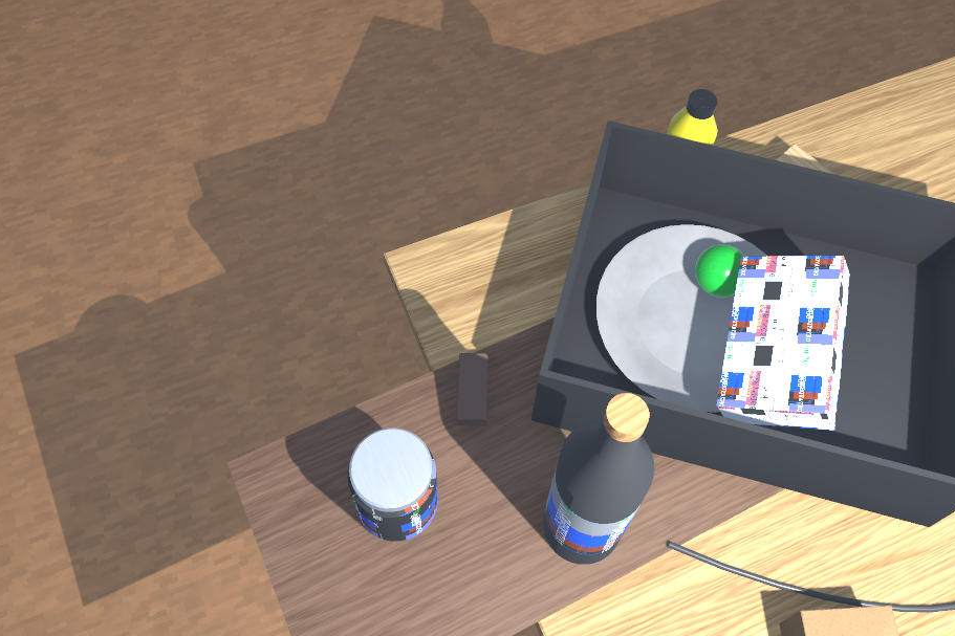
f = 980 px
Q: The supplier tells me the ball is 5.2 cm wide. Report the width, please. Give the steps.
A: Physical span = 5.2 cm (your figure)
So the width is 5.2 cm.
